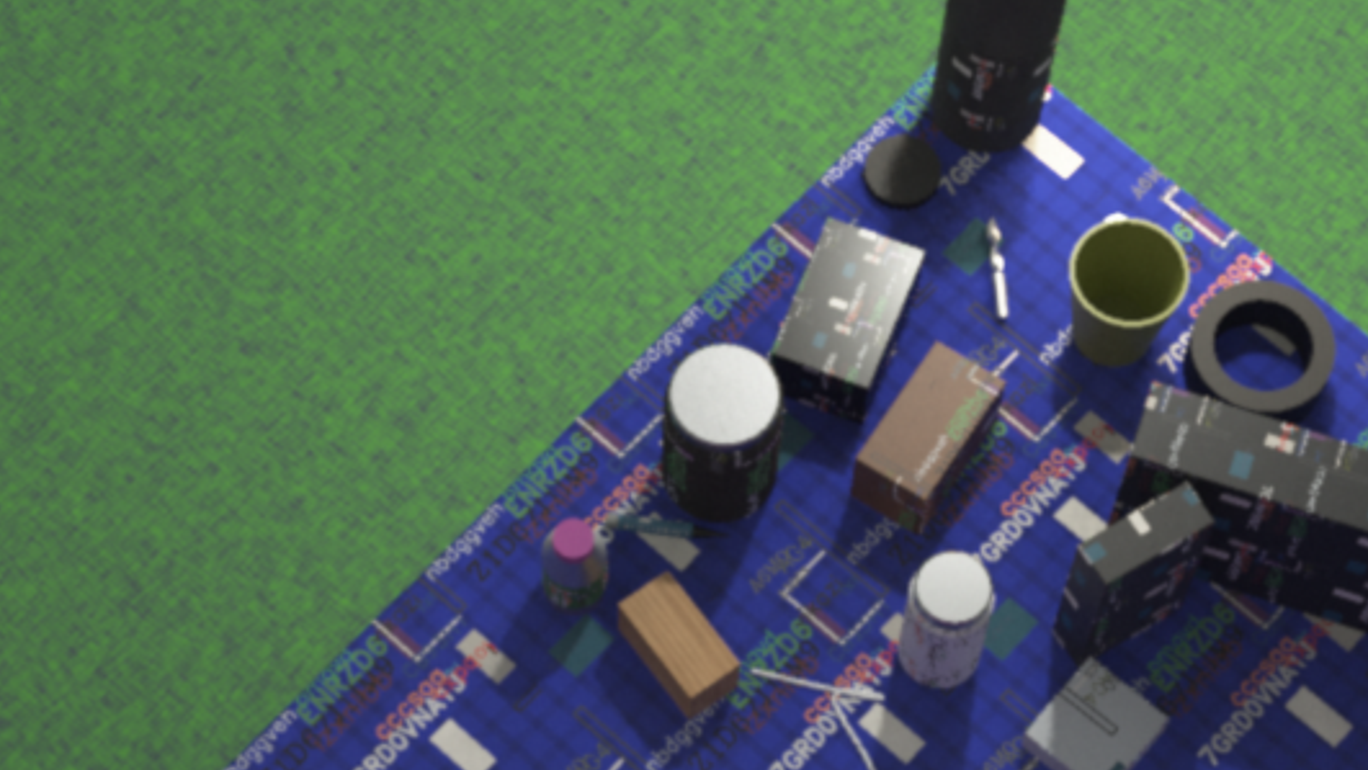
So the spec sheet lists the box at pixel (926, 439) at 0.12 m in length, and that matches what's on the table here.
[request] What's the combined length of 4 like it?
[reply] 0.48 m
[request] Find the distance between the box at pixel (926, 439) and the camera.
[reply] Roughly 2.66 m
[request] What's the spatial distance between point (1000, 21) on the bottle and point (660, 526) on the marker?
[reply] Roughly 0.41 m
